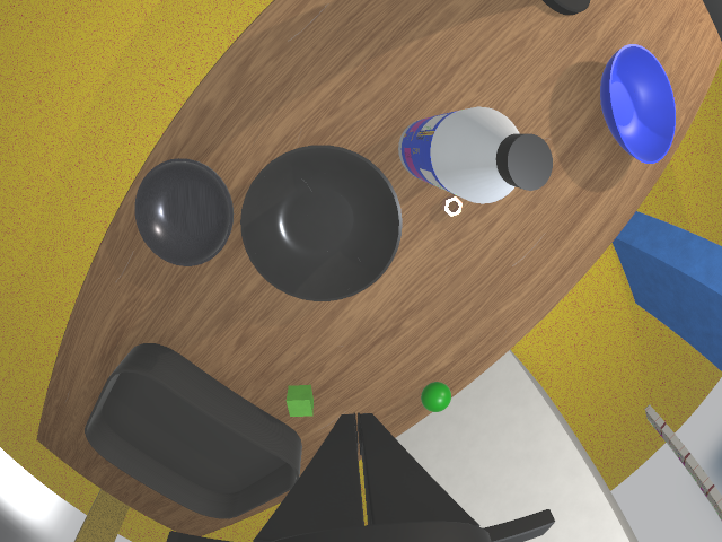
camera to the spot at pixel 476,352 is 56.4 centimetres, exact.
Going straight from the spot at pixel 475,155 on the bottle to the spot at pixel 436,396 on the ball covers 42.6 centimetres.
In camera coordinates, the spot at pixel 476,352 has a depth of 56.4 centimetres.
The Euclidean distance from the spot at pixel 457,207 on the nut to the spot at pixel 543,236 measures 17 centimetres.
